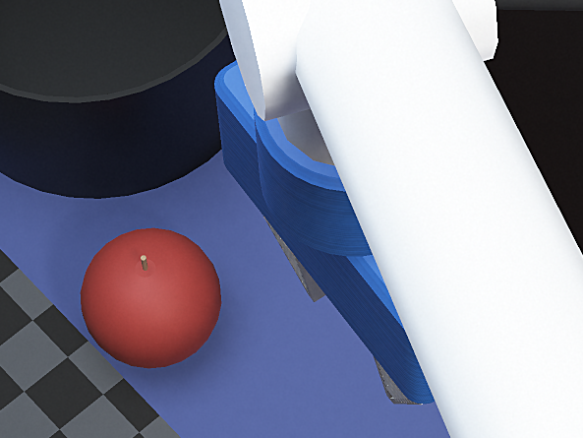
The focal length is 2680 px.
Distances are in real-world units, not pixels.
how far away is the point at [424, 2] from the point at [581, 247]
~1273 millimeters

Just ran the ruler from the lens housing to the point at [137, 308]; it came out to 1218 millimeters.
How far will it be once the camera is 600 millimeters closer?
It works out to 618 millimeters.

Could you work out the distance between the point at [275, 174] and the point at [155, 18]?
I get 482 millimeters.

